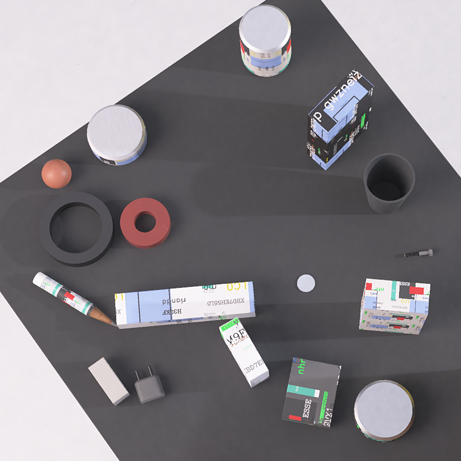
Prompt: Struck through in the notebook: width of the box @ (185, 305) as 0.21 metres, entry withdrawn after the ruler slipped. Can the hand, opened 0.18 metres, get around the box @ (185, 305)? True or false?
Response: true

